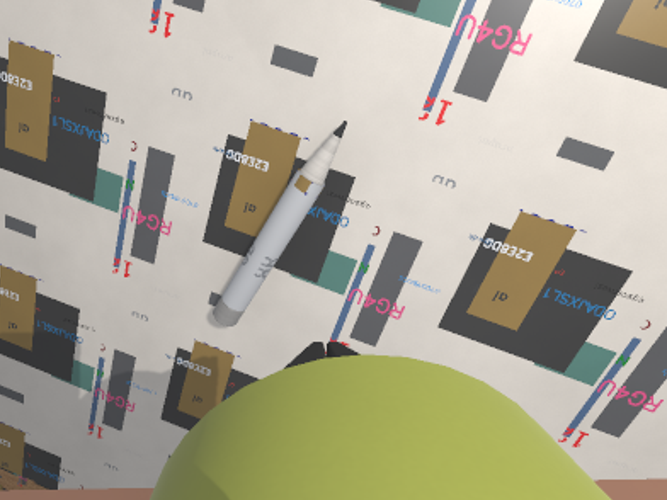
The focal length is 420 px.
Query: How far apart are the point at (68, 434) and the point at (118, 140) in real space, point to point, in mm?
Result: about 257 mm
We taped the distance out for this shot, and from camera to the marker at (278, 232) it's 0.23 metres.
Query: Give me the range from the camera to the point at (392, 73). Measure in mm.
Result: about 214 mm
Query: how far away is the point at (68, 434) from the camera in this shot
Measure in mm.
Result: about 324 mm
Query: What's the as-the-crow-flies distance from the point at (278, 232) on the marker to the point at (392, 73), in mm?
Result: about 100 mm
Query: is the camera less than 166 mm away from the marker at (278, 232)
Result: no
